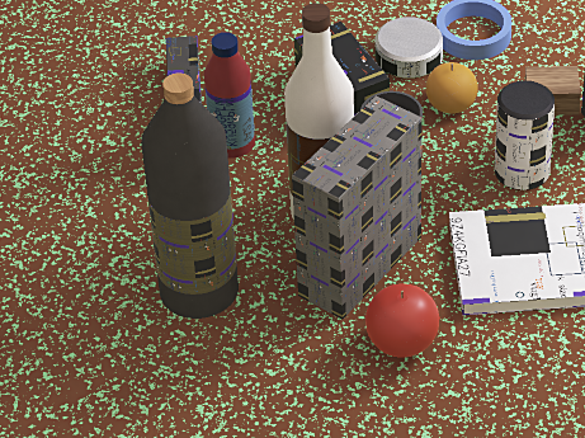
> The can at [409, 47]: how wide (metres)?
Approximately 0.08 meters.
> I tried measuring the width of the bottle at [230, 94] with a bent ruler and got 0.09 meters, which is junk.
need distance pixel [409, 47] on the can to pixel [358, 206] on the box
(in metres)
Approximately 0.41 meters.
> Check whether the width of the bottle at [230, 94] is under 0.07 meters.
Yes.
